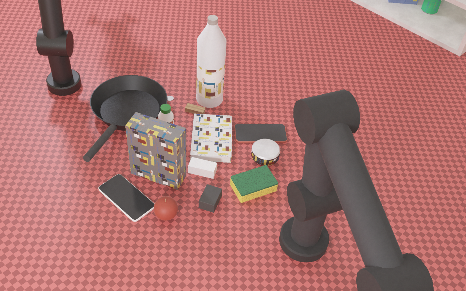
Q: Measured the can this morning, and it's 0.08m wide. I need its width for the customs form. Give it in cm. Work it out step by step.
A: Physical size = 8.0 cm (your figure)
So the width is 8.0 cm.
